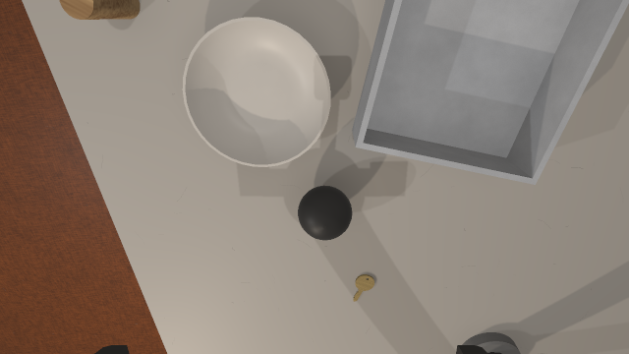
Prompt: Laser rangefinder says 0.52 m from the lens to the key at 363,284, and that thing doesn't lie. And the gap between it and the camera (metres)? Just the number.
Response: 0.52

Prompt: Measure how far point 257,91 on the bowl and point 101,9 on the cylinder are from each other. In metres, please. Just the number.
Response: 0.163

